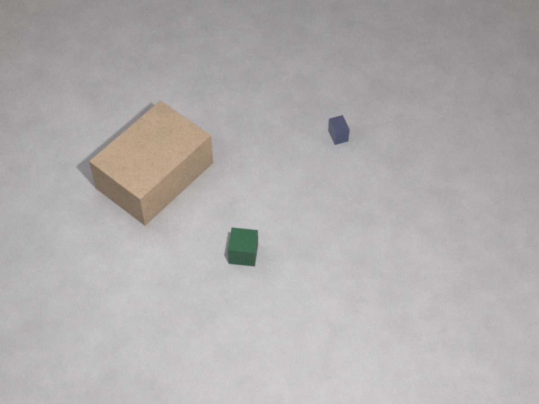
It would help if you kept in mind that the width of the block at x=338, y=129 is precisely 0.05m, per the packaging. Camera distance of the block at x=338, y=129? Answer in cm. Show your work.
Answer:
True size = 5.0 cm (from the question)
Endpoints: (328, 132), (348, 127)
Size in the image = sqrt((348 - 328)^2 + (132 - 127)^2) = 21 px
Focal length ≈ 1010 px
Distance from the camera = focal length * true size / size in the image = 1010 * 5.0 / 21 = 240.5 cm
